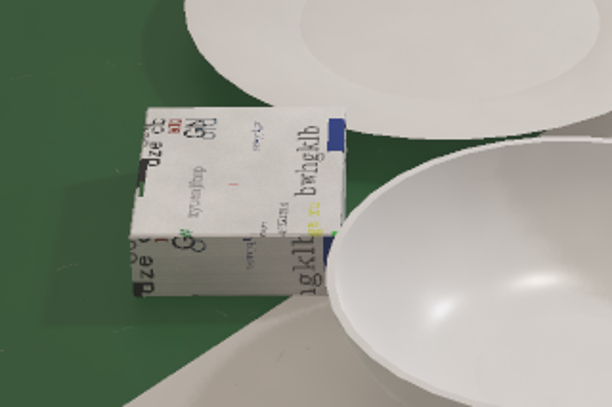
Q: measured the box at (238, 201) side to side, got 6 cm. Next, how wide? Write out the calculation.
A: Physical span ~ 6.0 cm (given)
Answer: 6.0 cm
